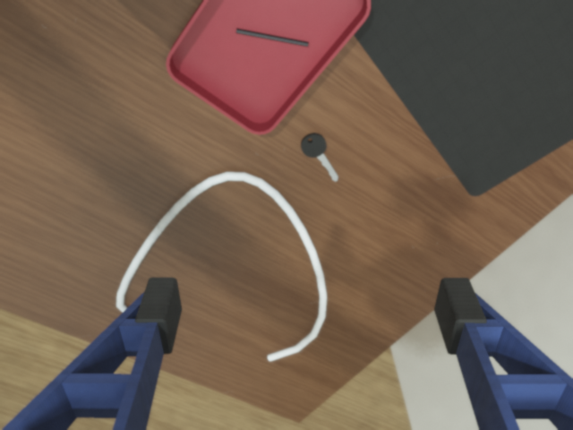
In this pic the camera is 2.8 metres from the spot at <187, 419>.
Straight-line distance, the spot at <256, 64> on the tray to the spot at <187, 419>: 2.692 metres.
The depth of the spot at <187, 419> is 2.8 metres.
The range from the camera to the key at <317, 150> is 0.532 metres.
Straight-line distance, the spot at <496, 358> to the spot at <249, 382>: 0.636 metres.
